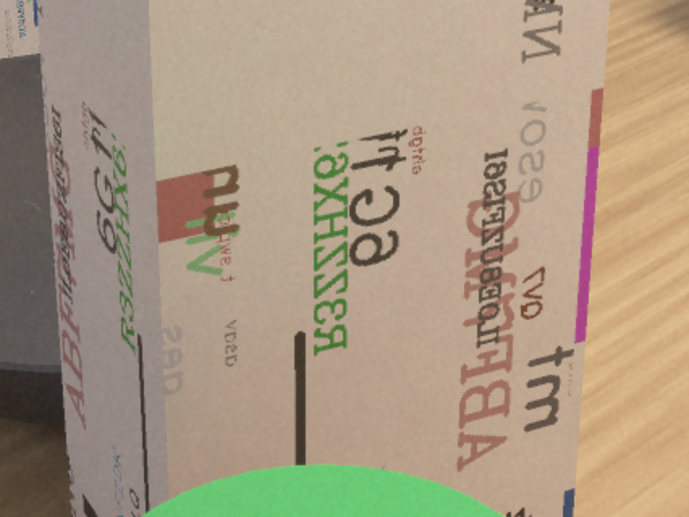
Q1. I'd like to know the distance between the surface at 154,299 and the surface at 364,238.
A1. ~41 mm

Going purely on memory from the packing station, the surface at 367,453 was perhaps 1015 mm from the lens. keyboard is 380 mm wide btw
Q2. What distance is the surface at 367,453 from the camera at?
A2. ~423 mm

